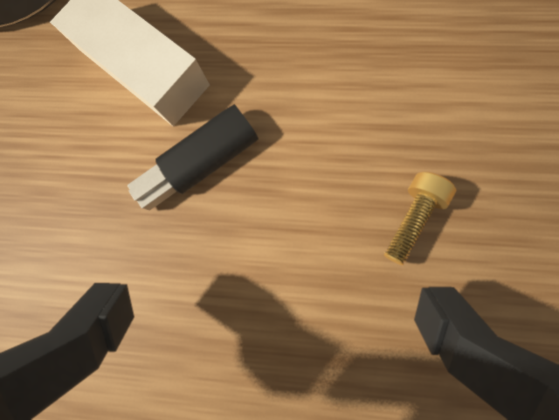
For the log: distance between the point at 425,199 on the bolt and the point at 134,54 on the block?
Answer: Roughly 12.5 cm.
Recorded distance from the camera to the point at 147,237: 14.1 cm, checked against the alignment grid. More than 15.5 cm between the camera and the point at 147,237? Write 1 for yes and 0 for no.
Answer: 0
